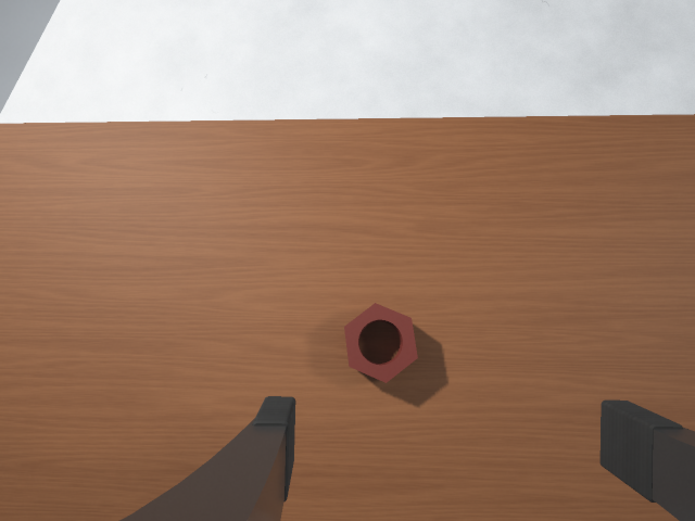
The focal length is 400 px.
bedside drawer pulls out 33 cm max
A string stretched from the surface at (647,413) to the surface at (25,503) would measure 32 cm.
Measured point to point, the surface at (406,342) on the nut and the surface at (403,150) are 13 cm apart.
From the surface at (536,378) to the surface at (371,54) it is 24 cm.
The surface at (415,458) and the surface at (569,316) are 12 cm apart.
